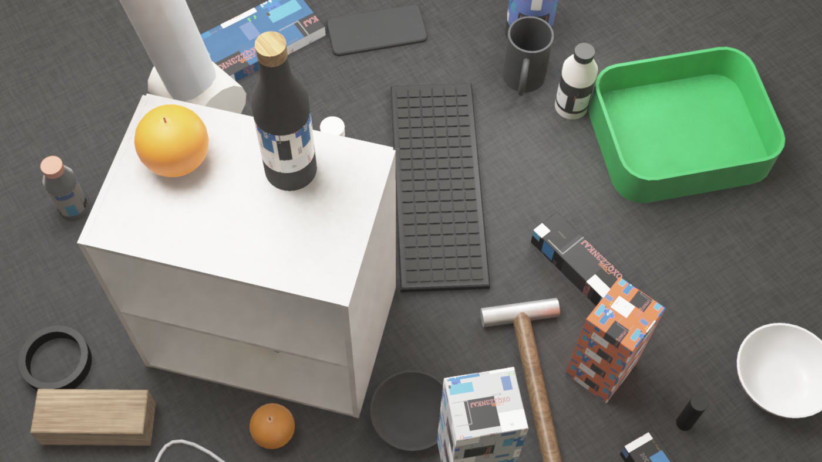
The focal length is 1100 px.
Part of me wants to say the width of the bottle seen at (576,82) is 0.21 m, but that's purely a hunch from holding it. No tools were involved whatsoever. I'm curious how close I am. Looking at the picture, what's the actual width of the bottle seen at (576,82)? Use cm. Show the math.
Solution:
Distance ≈ 167.4 cm
Opposite edges: (560, 76), (593, 85)
Apparent size = sqrt((593 - 560)^2 + (85 - 76)^2) = 34 px
Actual size = distance * apparent size / focal length = 167.4 * 34 / 1100 = 5.2 cm
